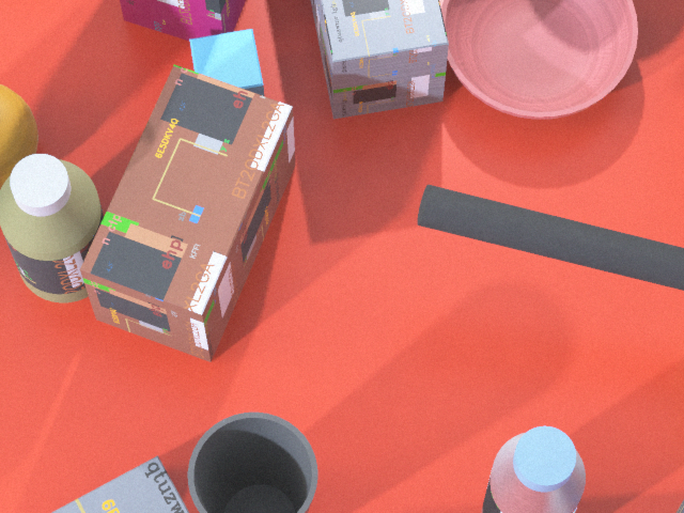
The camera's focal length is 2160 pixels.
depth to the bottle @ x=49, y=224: 1134 millimeters
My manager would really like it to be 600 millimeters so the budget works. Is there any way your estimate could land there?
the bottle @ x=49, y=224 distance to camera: 1134 millimeters
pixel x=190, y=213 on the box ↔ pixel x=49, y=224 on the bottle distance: 74 millimeters
